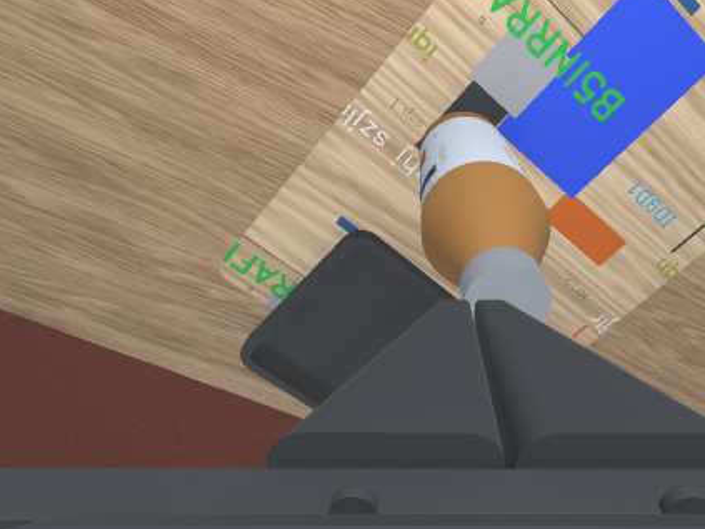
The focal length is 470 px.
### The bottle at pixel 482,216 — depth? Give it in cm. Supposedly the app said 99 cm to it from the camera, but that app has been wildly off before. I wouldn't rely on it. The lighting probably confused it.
17.4

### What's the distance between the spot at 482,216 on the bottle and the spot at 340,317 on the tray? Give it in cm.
21.7

